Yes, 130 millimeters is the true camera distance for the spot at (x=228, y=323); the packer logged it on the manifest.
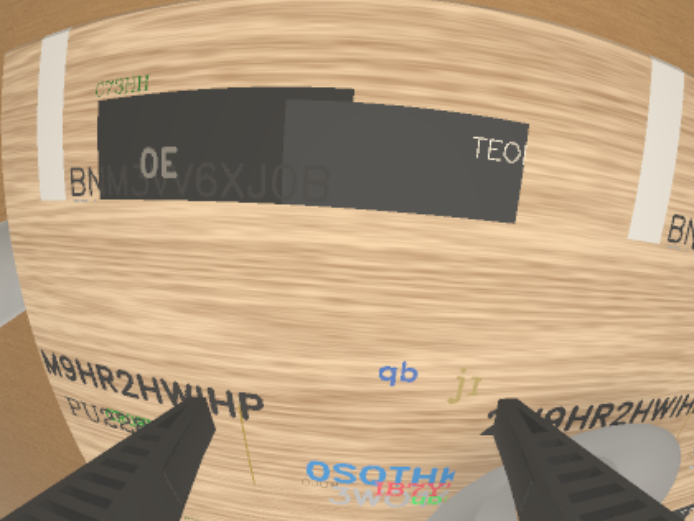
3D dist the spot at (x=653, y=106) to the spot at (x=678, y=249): 56 millimeters
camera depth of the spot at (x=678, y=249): 106 millimeters
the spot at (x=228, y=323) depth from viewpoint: 130 millimeters
